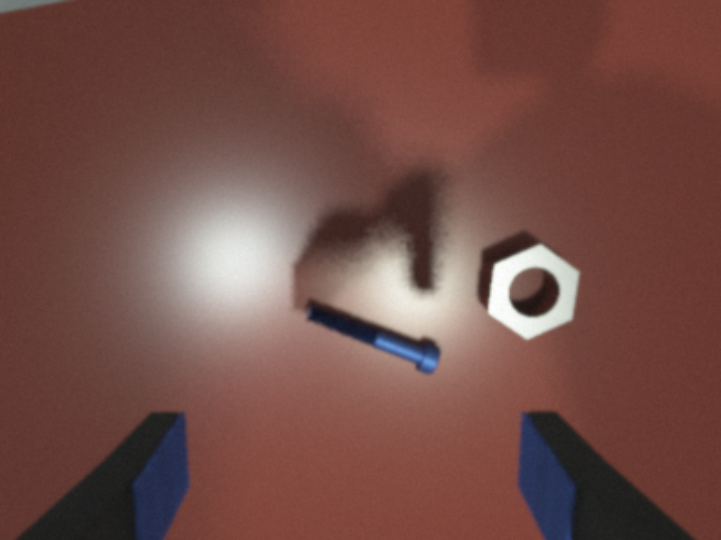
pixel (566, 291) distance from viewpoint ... 9 inches.
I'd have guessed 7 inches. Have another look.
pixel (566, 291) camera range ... 9 inches.
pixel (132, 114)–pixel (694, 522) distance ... 12 inches.
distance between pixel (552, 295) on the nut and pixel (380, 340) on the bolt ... 3 inches.
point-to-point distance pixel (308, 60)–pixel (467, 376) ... 6 inches.
